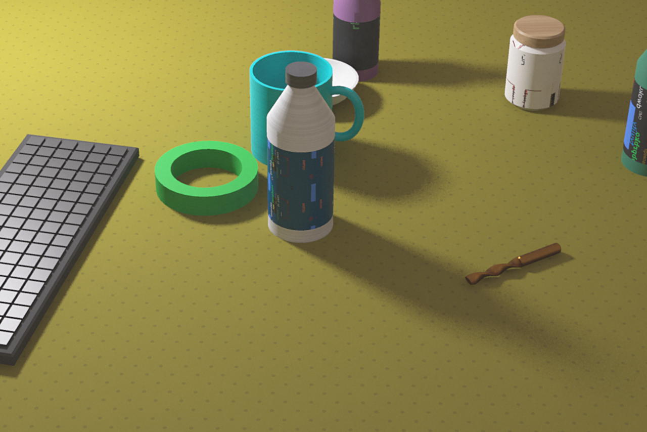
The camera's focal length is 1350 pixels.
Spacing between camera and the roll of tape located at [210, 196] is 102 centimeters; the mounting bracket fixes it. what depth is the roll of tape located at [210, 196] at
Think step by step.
Depth = 102.0 cm (given)
So the depth is 102.0 cm.
